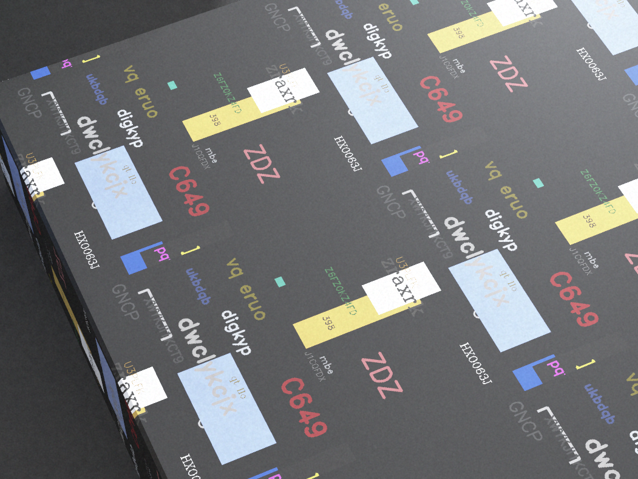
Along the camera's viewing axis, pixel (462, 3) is 405mm out.
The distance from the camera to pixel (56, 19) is 452mm.
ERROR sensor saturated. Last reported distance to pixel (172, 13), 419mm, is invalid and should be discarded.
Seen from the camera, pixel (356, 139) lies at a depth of 382mm.
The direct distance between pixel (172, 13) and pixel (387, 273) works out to 120mm.
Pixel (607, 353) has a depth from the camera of 349mm.
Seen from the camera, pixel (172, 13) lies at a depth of 452mm.
